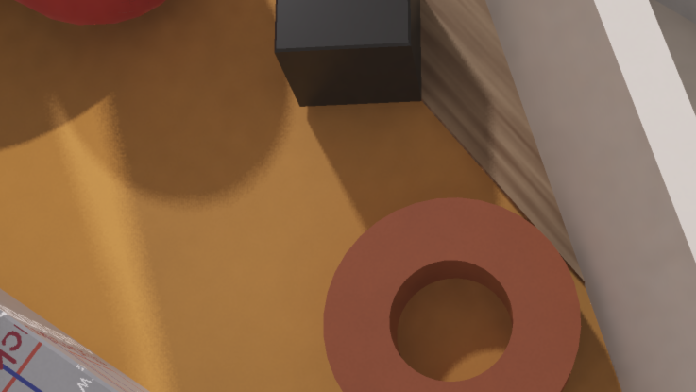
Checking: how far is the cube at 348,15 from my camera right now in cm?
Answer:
27.5
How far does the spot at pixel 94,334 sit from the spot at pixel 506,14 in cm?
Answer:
14.5
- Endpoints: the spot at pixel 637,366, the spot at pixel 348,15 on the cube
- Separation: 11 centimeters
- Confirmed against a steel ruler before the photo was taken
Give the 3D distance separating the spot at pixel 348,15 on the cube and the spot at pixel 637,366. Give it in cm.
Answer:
11
